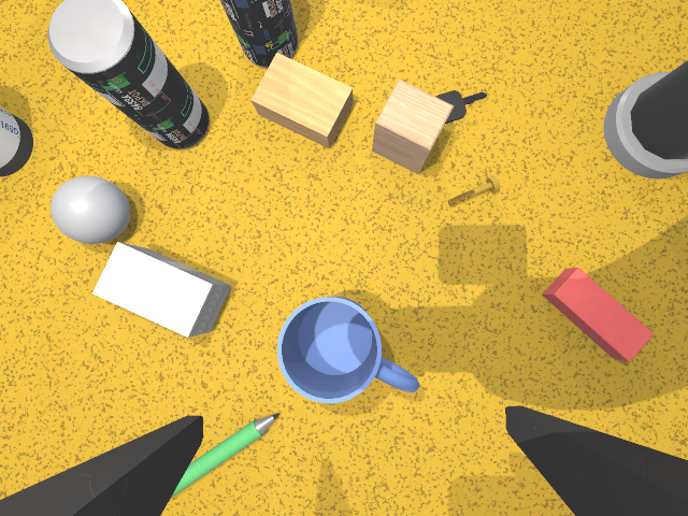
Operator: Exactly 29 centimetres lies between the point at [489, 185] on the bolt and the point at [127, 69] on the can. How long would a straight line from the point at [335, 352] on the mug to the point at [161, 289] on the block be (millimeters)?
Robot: 152 mm
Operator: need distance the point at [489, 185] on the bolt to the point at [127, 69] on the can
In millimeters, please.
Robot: It comes to 290 mm.
